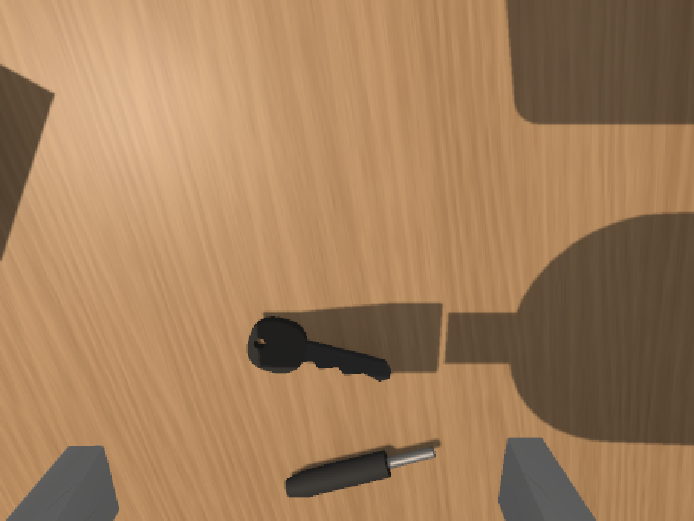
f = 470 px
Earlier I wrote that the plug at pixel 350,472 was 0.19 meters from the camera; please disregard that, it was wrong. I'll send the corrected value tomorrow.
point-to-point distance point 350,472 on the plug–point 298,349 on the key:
0.05 meters.
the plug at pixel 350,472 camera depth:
0.17 meters.
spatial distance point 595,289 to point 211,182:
0.13 meters.
